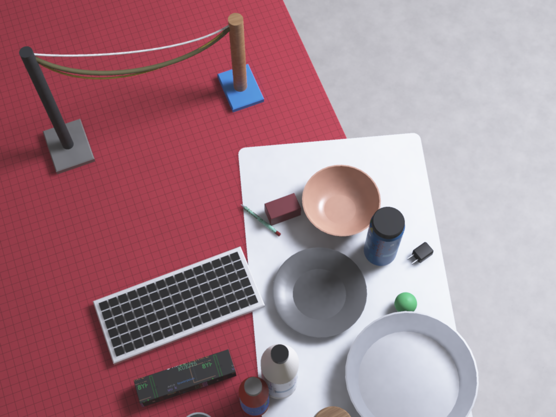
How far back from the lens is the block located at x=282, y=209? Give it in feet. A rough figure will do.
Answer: Around 6 feet.
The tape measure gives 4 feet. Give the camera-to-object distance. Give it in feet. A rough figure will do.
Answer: Based on your figure, 4 feet.
